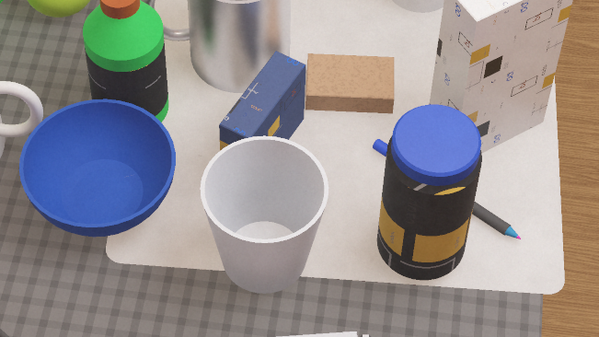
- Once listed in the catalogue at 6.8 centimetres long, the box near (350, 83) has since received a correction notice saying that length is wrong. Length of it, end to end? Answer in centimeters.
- 7 centimetres
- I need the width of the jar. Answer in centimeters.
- 6.5 centimetres
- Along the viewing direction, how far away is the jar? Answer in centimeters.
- 104 centimetres
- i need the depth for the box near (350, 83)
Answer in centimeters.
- 122.7 centimetres
